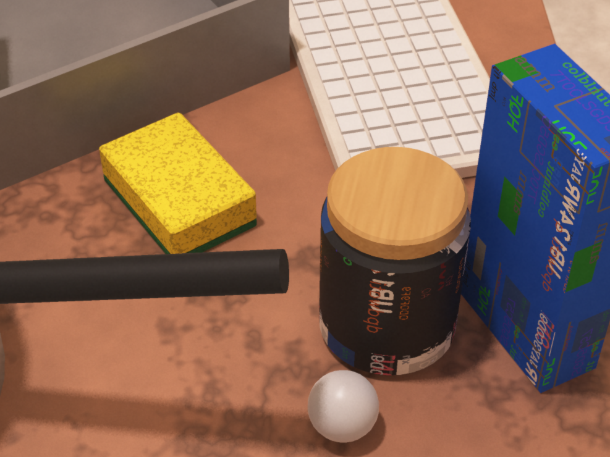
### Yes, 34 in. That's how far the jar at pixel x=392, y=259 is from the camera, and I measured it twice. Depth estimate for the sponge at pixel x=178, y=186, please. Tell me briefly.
The sponge at pixel x=178, y=186 has a depth from the camera of 41.2 in.

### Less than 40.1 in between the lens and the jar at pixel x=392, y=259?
Yes

